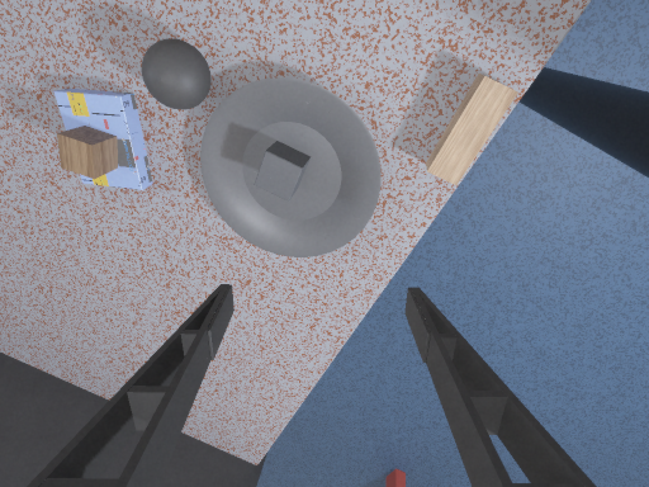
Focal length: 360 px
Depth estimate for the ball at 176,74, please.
around 11.7 in
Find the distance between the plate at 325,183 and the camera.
around 14.7 in
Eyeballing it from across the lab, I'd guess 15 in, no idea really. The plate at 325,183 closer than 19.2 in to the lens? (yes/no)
yes
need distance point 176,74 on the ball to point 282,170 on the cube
around 4.5 in
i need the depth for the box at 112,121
around 14.3 in
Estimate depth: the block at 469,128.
around 11.9 in
